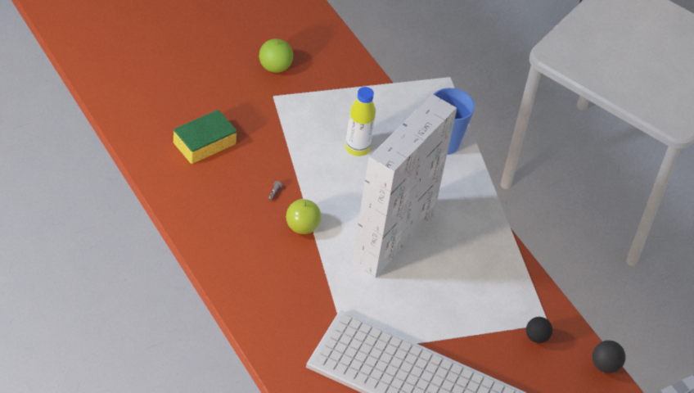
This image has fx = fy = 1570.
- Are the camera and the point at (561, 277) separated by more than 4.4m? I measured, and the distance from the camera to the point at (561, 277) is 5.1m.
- Yes.
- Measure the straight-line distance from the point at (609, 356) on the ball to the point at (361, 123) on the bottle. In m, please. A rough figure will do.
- Roughly 0.8m.
